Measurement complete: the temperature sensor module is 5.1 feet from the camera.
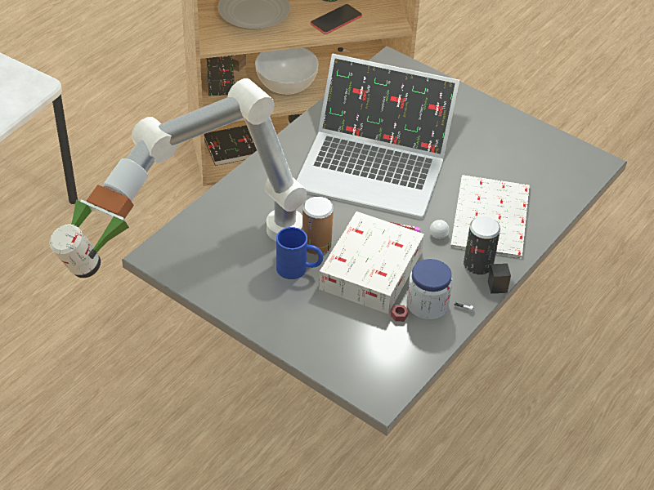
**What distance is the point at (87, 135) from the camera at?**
~13.2 feet.

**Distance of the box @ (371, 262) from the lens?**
~8.5 feet.

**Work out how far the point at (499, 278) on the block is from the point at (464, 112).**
~2 feet.

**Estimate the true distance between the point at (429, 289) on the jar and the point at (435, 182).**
~1.4 feet.

